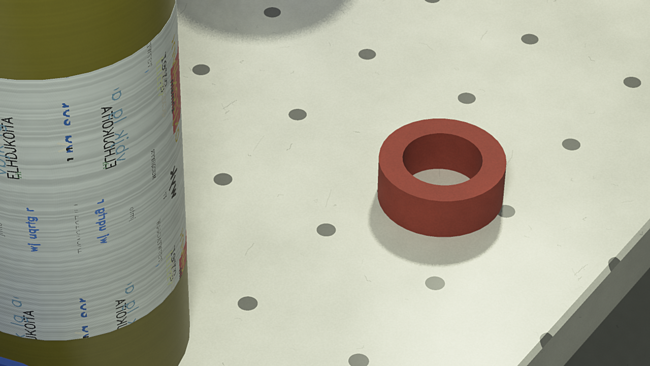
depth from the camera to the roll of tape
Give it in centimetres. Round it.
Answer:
83
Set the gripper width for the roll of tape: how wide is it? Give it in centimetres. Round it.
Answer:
5
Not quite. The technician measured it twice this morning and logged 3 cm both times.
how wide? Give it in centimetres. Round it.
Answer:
3
